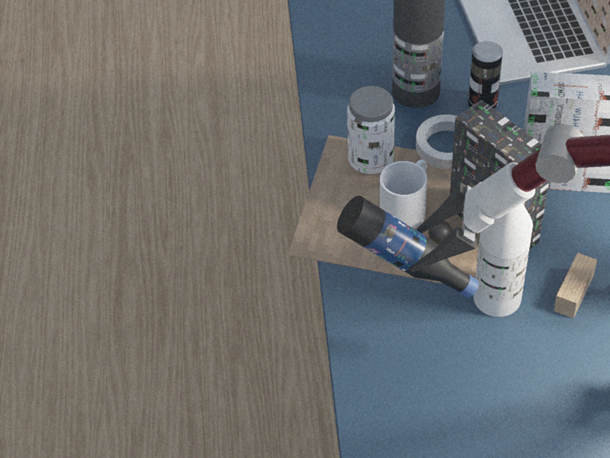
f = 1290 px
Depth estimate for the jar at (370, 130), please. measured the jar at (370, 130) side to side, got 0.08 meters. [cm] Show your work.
Real size ≈ 8.0 cm (from the question)
Edges: (348, 130), (393, 130)
Size in the image = 393 - 348 = 45 px
Distance from the camera = focal length * real size / size in the image = 1290 * 8.0 / 45 = 229.3 cm
